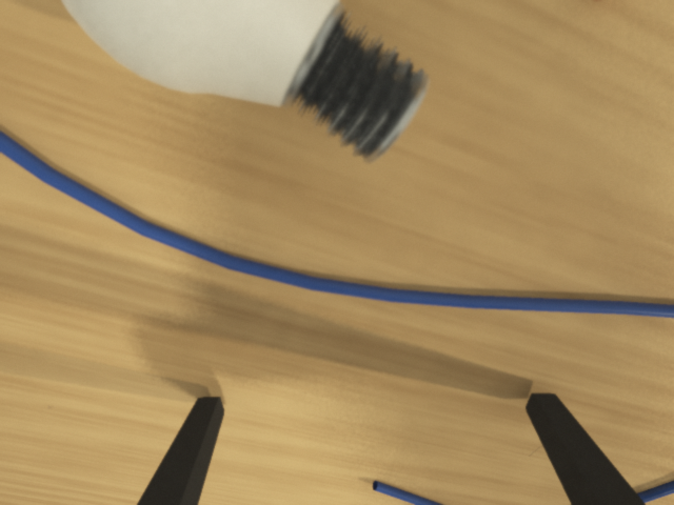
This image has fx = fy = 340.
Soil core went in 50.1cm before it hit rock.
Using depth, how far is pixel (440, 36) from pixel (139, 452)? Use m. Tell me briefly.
Just about 0.169 m.
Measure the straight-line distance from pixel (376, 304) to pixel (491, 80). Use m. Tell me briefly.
Somewhere around 0.06 m.
